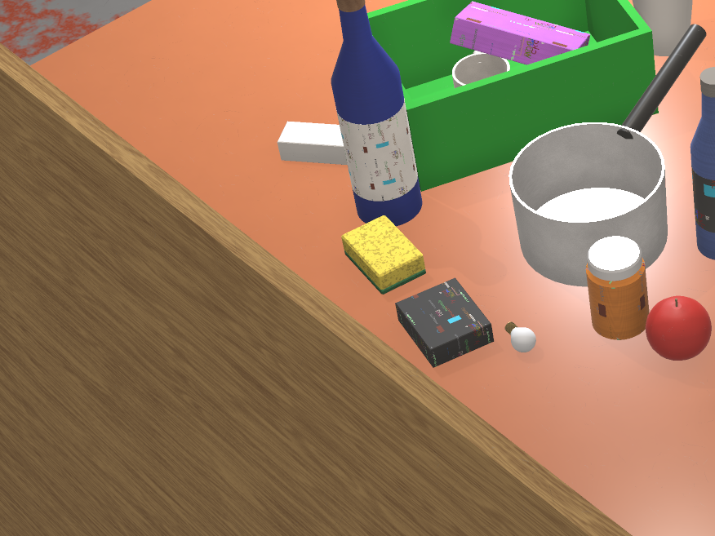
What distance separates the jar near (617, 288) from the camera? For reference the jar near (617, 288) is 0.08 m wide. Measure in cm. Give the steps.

Real size ≈ 8.0 cm (given)
Edges: (588, 290), (646, 285)
Apparent size = √((646 − 588)² + (290 − 285)²) = 58 px
Focal length ≈ 2250 px
Distance from the camera = focal length × real size / apparent size = 2250 × 8.0 / 58 = 310.3 cm
